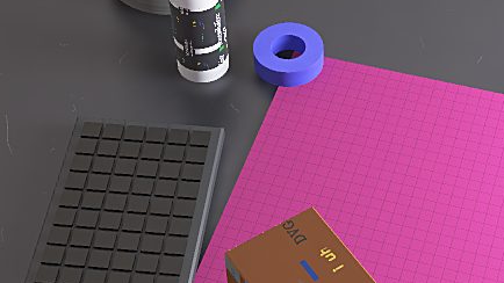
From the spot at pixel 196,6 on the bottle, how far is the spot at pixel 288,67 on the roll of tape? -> 0.105 m
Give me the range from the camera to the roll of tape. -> 1.045 m
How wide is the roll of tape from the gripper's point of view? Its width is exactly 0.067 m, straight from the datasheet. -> 0.067 m
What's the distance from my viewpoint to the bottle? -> 1.053 m
